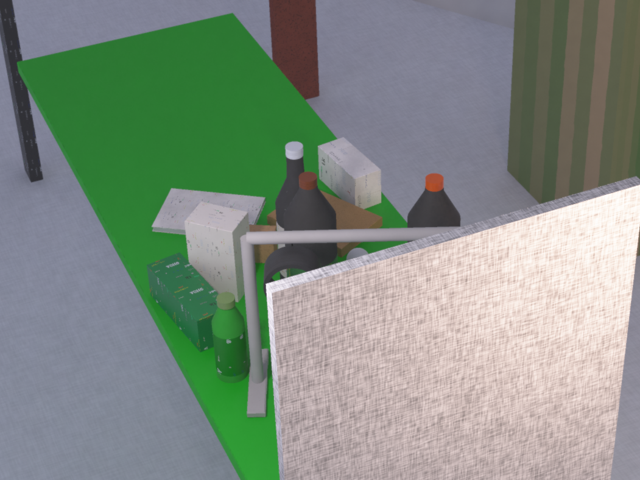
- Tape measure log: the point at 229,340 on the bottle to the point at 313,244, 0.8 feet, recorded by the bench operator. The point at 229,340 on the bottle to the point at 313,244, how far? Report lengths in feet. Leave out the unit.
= 0.8
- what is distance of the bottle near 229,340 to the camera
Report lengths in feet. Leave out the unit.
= 9.4
